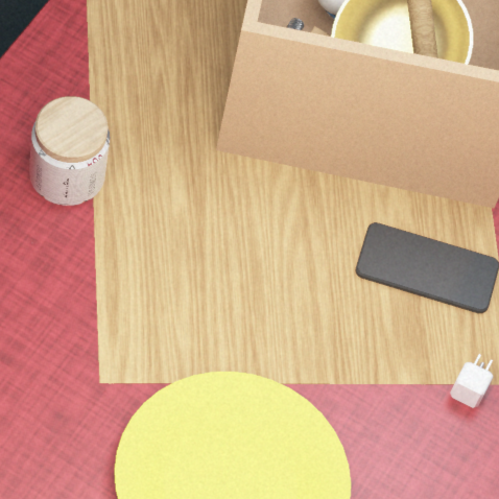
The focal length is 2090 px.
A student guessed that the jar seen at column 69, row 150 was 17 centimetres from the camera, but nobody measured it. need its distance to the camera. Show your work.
Real size ≈ 7.8 cm
Edge pixels: (30, 148), (106, 153)
Size in pixels = √((106 - 30)² + (153 - 148)²) = 76 px
Distance = focal length · real size / size in pixels = 2090 · 7.8 / 76 = 214.5 cm
